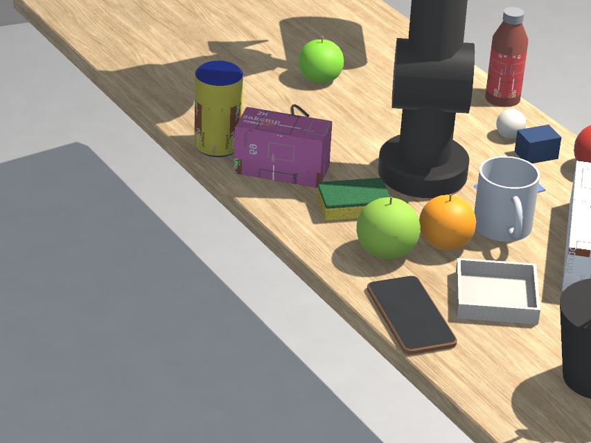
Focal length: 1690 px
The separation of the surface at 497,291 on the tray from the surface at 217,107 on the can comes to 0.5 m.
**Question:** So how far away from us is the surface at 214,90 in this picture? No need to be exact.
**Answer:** 2.4 m

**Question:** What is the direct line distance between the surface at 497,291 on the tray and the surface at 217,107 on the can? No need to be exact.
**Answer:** 0.5 m

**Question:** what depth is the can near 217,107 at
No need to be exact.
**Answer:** 2.4 m

